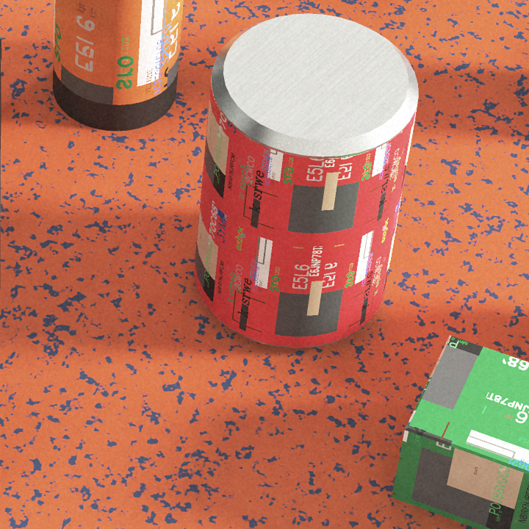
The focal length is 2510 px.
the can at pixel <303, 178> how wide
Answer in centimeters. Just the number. 7.2
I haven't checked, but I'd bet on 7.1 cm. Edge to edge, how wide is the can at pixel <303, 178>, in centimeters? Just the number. 7.2
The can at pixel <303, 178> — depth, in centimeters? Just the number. 87.9
